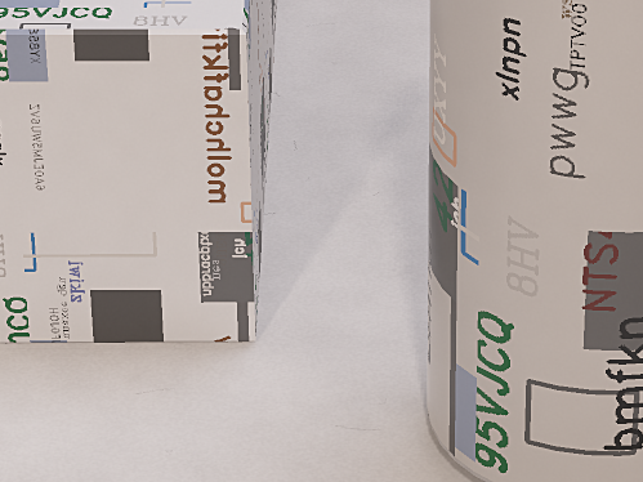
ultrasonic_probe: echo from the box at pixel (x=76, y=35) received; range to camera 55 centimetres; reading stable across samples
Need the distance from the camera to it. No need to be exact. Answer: 55 centimetres
